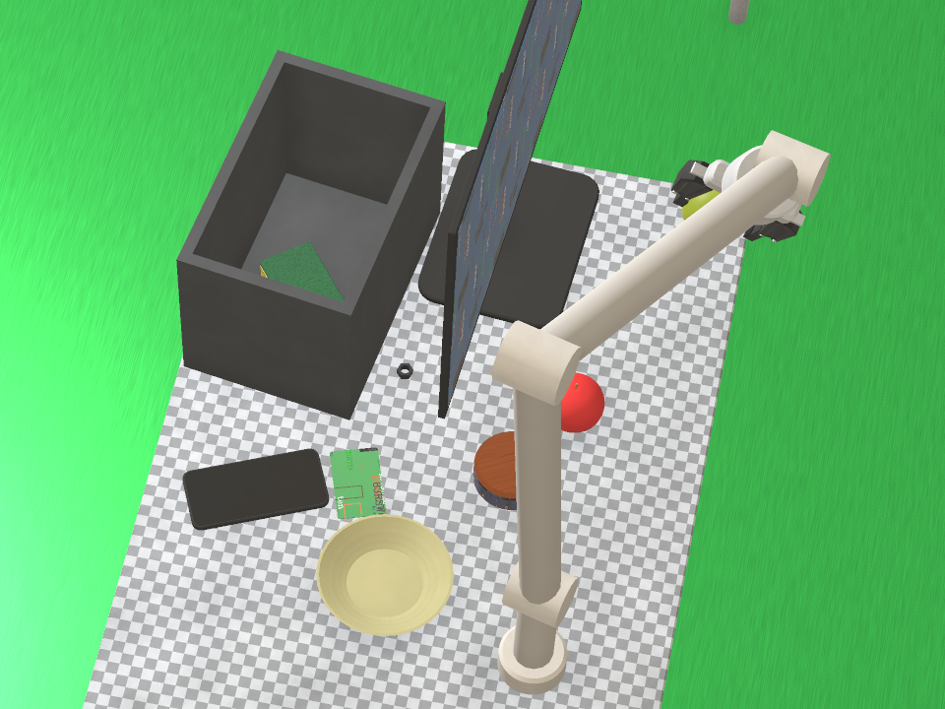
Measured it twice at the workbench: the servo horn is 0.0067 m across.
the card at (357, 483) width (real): 0.05 m
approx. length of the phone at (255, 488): 0.15 m
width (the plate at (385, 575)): 0.15 m
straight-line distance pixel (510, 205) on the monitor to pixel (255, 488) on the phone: 0.43 m
